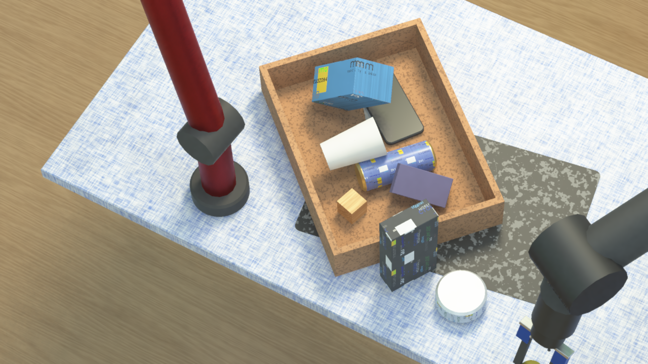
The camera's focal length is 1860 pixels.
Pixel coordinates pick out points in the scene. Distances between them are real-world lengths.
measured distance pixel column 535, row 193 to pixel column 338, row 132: 0.36 m
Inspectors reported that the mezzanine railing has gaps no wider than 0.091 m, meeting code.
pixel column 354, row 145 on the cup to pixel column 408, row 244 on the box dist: 0.23 m
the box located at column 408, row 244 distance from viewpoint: 2.98 m
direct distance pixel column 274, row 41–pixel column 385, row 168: 0.37 m
